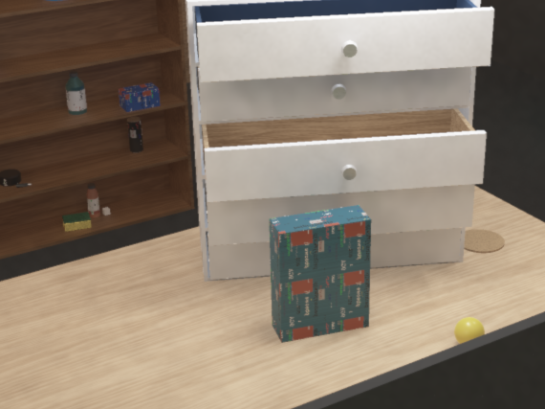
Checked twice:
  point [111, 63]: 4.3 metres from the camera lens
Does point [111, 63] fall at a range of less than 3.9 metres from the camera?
no
